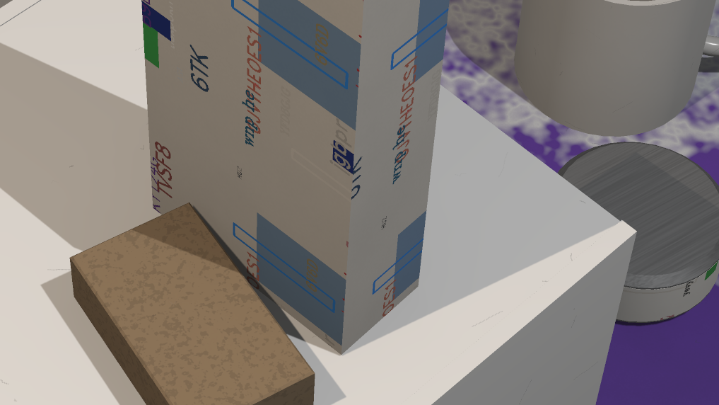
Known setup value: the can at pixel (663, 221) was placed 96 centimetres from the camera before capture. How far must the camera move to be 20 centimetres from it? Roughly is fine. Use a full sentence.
That comes to 76 centimetres.
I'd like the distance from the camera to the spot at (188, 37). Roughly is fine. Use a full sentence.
The camera sees the spot at (188, 37) at a depth of 64 centimetres.
